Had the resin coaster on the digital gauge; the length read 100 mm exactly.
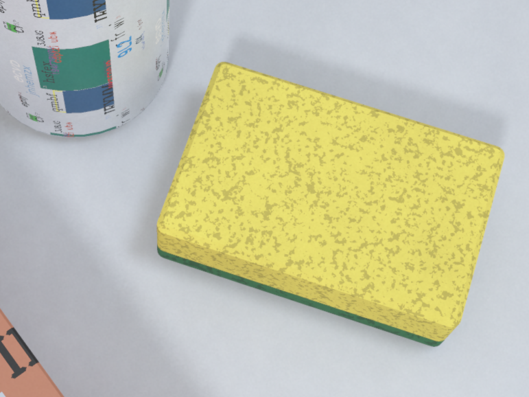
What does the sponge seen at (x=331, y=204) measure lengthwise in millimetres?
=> 99 mm
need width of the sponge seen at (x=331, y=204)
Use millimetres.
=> 69 mm
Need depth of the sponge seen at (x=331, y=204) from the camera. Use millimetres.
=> 362 mm
